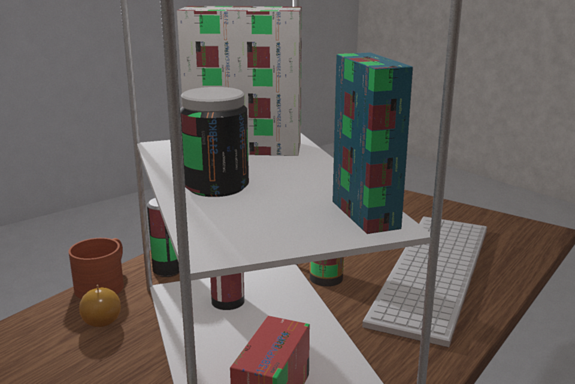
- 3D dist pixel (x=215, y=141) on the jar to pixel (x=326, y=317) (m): 0.378
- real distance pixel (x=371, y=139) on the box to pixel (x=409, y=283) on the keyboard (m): 0.489
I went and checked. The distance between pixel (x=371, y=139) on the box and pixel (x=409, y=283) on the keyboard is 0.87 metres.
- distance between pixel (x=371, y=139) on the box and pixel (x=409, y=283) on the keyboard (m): 0.87
